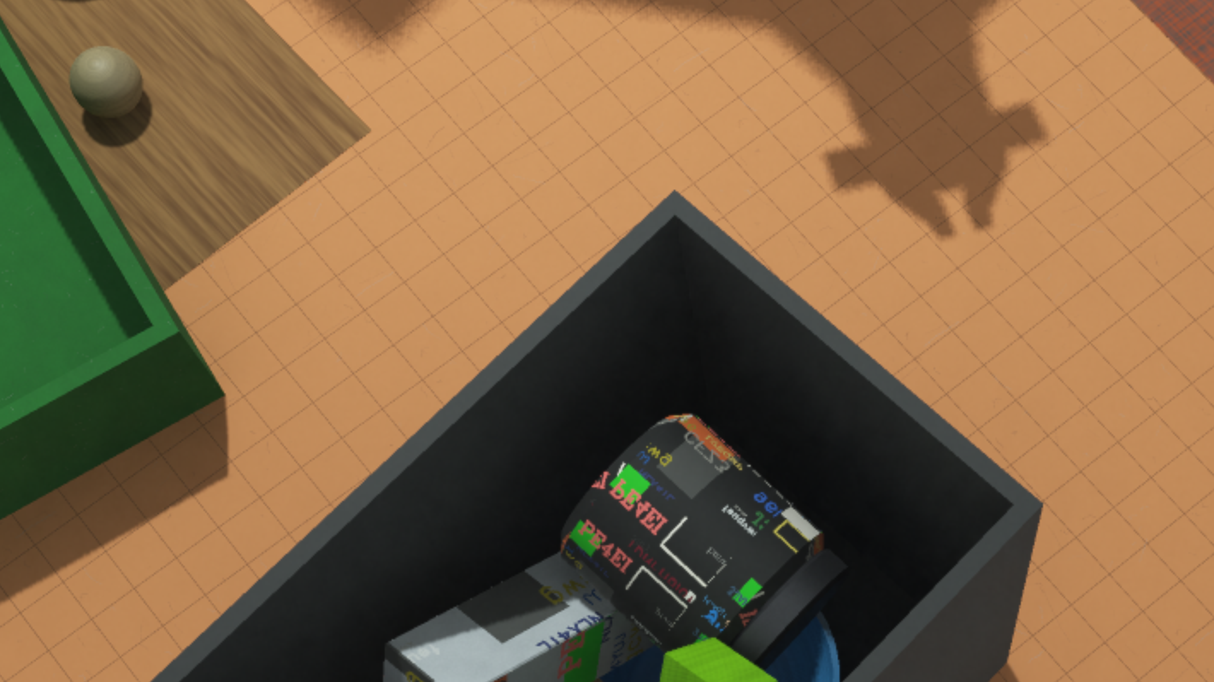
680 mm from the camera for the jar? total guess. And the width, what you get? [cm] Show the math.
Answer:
Distance from the camera: about 85.5 cm
Edge pixels: (609, 469), (793, 638)
Size in the image = sqrt((793 - 609)^2 + (638 - 469)^2) = 250 px
Focal length: about 2100 px
Actual size = distance from the camera * size in the image / focal length = 85.5 * 250 / 2100 = 10.2 cm
